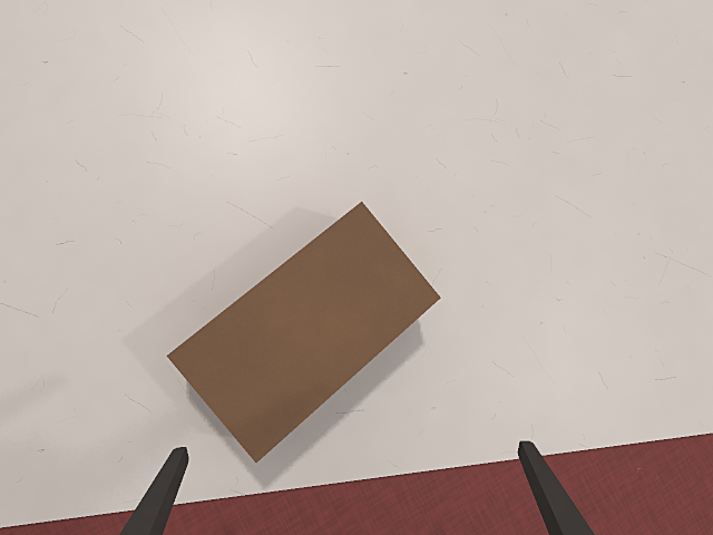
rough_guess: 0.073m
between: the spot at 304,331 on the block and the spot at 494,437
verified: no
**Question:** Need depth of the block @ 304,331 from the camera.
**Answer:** 0.184m

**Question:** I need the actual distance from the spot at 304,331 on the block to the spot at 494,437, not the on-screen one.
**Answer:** 0.115m

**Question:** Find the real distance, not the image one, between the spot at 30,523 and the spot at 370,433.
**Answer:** 0.145m

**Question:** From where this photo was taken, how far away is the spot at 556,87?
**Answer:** 0.262m

